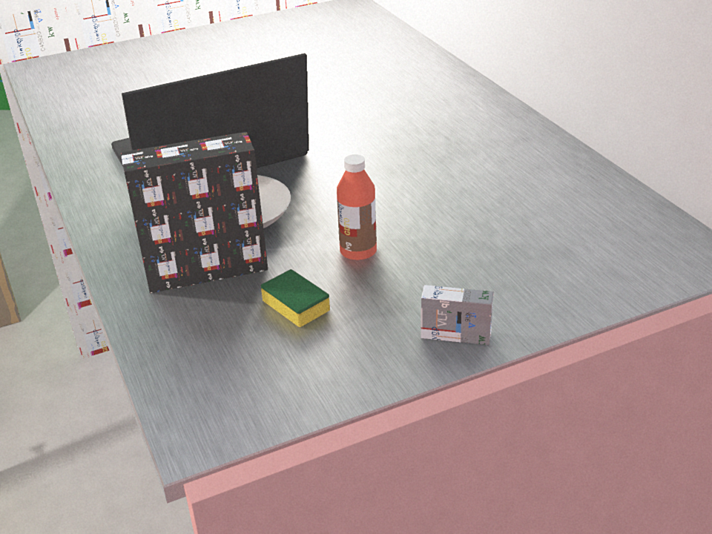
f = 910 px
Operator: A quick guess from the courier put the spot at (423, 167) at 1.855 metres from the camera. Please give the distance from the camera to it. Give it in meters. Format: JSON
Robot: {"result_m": 1.587}
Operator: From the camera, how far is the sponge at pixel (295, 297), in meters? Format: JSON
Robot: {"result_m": 1.248}
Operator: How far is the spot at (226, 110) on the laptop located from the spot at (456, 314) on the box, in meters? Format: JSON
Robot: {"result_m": 0.572}
